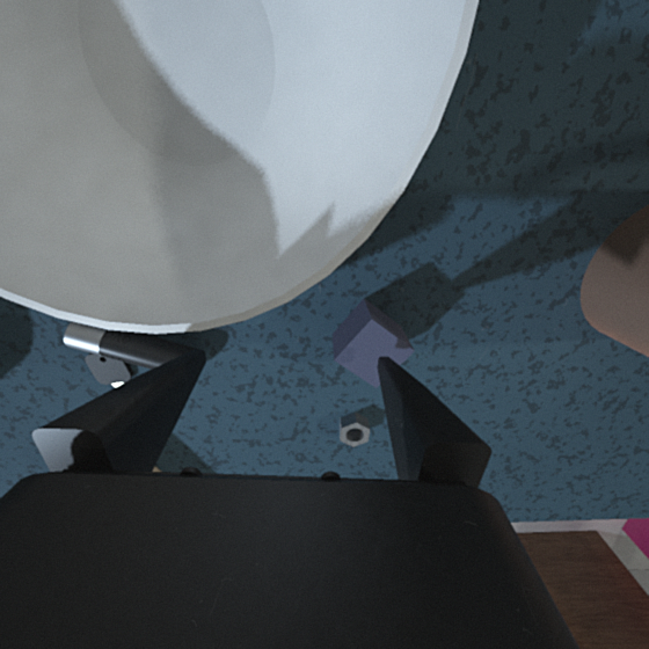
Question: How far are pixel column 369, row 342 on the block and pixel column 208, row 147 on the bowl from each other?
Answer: 0.116 m

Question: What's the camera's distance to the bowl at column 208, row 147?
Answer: 0.129 m

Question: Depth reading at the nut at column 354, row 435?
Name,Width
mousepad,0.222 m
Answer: 0.203 m

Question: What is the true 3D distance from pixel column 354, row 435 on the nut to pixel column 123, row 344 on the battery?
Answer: 0.153 m

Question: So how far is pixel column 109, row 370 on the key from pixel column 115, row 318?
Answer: 0.103 m

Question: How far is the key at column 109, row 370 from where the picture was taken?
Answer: 0.179 m

